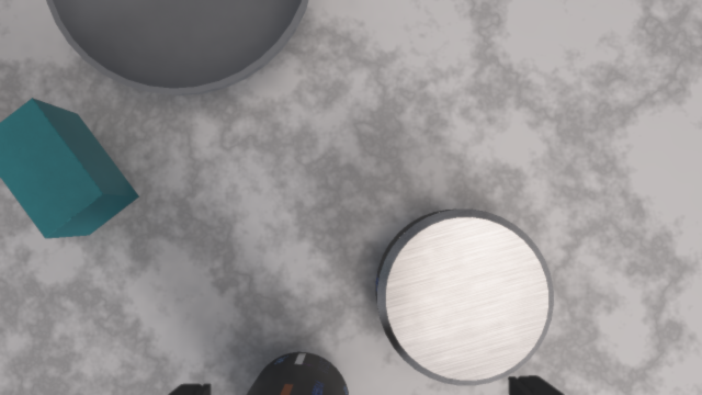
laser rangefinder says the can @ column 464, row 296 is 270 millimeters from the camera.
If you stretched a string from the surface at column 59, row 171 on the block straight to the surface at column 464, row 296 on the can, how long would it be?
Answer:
238 millimeters
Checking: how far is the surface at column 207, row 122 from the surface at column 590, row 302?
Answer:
272 millimeters
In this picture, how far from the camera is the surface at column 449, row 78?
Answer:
315 millimeters
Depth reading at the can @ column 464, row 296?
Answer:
270 millimeters
